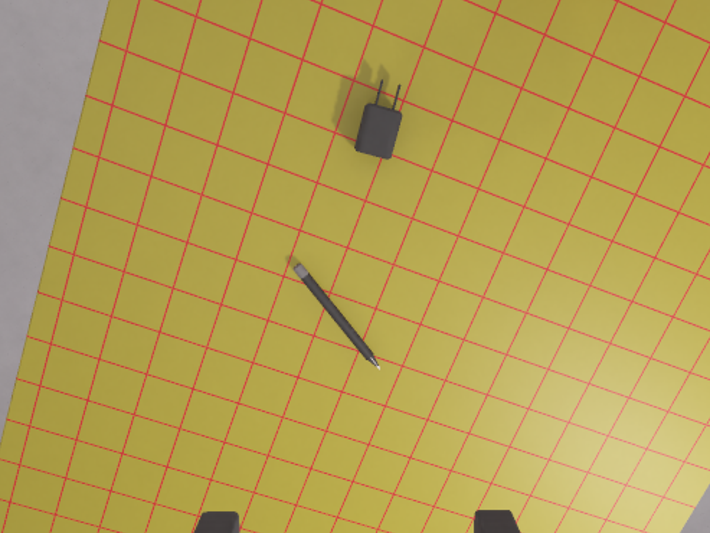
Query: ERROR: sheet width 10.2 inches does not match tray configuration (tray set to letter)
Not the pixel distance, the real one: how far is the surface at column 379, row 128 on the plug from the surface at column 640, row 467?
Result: 14.8 inches
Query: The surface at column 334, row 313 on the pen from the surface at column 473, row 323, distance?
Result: 4.5 inches
